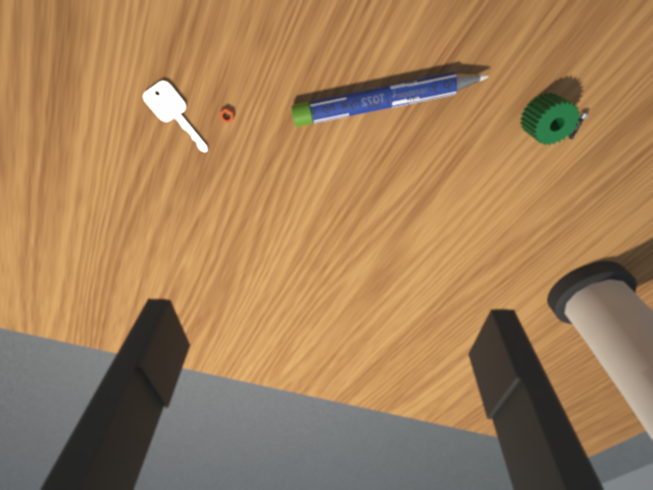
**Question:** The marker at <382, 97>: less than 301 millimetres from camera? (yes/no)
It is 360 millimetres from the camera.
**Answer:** No

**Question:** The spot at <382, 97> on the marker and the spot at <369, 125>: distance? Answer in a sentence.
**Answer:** It comes to 42 millimetres.

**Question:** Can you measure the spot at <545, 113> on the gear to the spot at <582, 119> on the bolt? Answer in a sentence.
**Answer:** I get 70 millimetres.

